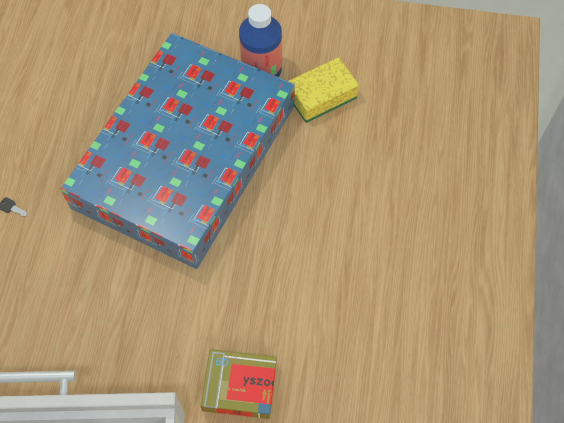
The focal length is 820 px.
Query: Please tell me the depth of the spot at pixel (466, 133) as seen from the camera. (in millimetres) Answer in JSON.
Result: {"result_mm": 1143}
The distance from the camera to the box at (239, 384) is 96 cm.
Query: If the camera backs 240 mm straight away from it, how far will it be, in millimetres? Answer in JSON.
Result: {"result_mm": 1200}
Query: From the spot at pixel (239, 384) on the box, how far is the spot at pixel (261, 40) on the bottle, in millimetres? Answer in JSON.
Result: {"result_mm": 453}
